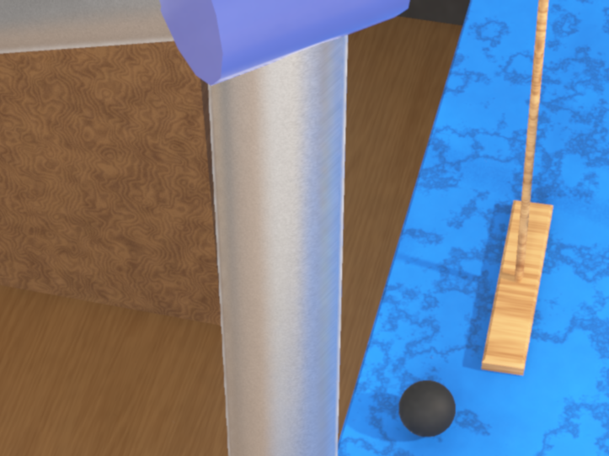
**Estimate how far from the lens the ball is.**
1.4 m

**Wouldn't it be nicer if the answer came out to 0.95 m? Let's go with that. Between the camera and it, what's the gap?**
1.4 m

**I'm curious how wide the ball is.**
0.04 m

